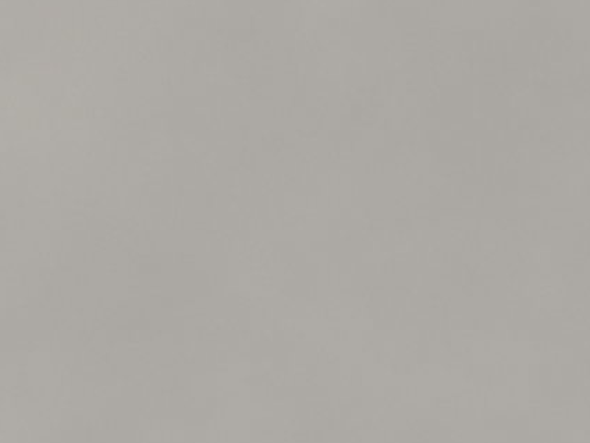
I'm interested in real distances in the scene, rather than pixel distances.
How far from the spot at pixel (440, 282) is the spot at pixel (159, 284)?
~0.062 meters
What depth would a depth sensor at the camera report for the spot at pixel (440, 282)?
Depth: 0.922 meters.
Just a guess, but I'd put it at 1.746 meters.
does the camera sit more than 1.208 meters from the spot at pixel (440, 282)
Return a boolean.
False
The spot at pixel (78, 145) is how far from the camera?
About 0.883 meters.
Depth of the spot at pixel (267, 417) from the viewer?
About 0.916 meters from the camera.
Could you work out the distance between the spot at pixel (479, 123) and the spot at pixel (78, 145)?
About 0.087 meters, straight-line.
